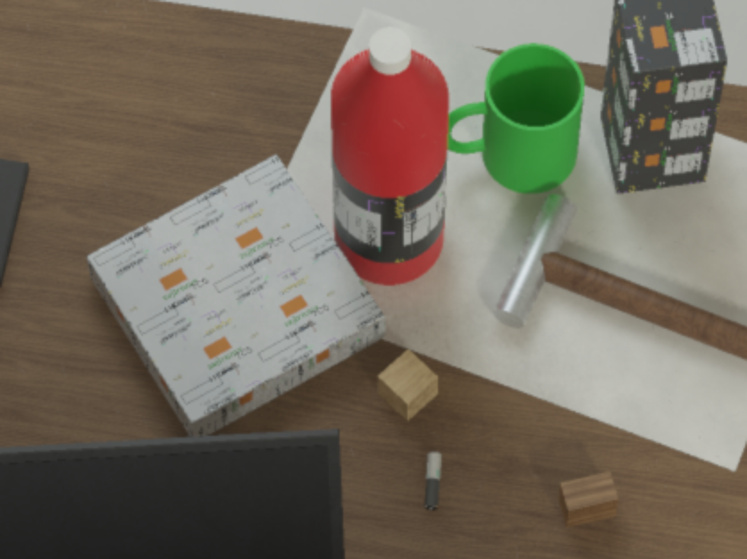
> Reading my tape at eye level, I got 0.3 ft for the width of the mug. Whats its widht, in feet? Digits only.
0.3
